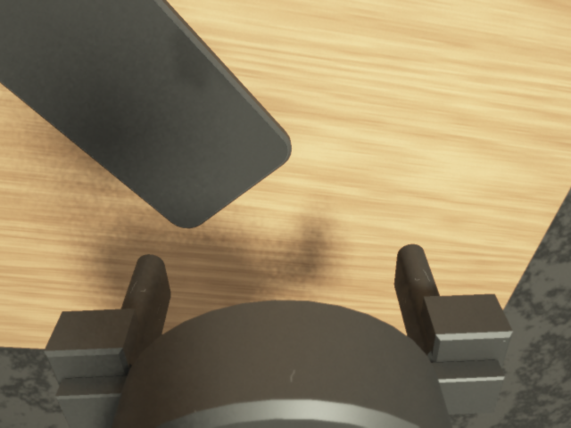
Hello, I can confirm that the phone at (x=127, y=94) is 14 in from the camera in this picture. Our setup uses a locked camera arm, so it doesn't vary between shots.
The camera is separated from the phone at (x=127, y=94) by 14 in.
